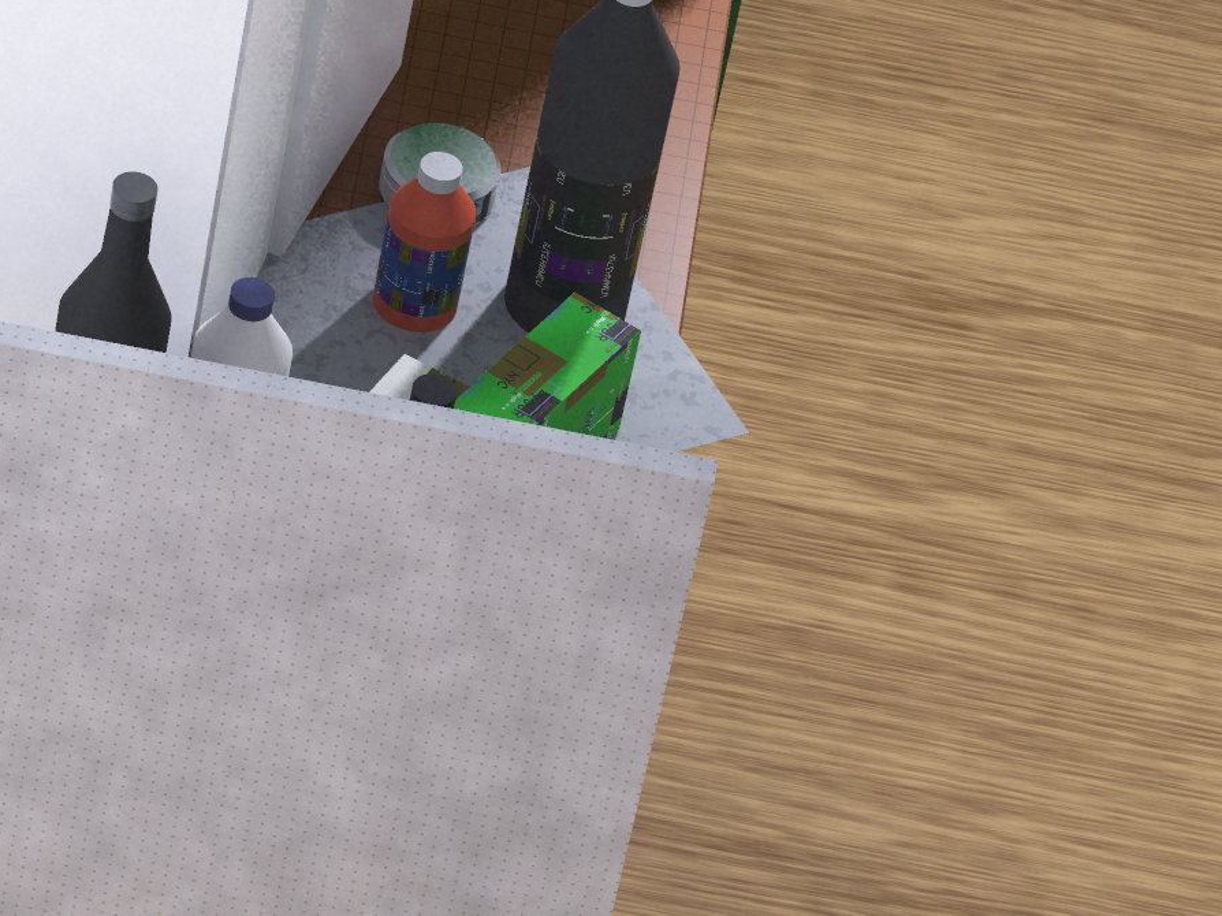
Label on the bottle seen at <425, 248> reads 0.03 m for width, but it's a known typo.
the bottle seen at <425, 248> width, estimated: 0.06 m
